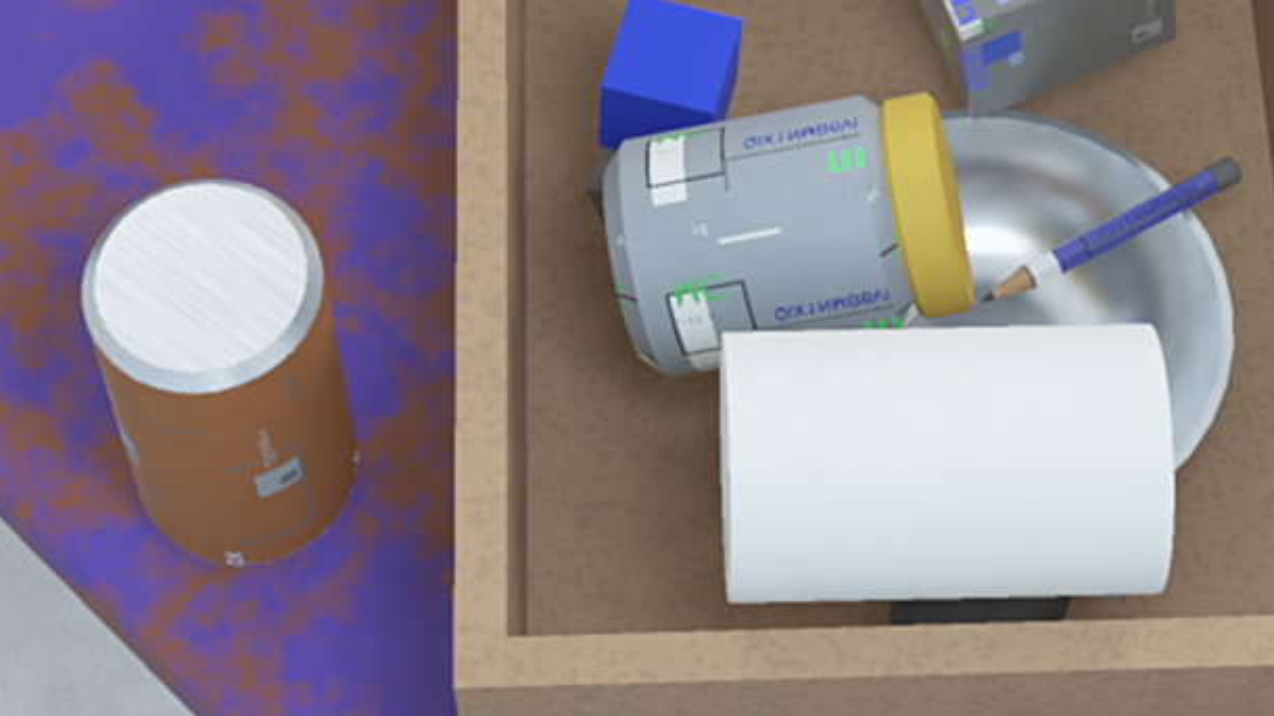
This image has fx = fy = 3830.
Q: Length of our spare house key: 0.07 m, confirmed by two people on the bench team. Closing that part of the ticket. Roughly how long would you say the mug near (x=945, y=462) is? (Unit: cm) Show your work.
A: Depth ≈ 96.0 cm
Opposite edges: (723, 467), (1172, 458)
Apparent size = √((1172 - 723)² + (467 - 458)²) = 449 px
Actual size = depth · apparent size / focal length = 96.0 · 449 / 3830 = 11.3 cm
